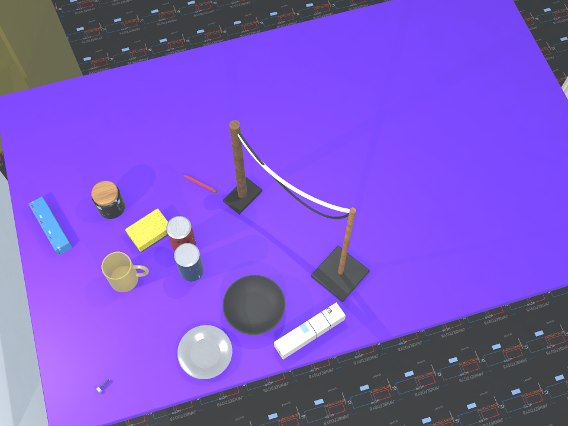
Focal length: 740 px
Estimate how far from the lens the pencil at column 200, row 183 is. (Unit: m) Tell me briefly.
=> 2.12 metres or so.
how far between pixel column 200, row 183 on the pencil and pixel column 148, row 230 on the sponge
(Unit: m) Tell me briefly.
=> About 0.21 metres, straight-line.
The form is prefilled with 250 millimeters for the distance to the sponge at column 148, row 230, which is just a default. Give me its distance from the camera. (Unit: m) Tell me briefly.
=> About 2.03 metres.
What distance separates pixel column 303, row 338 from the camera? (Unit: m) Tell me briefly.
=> 1.9 metres.
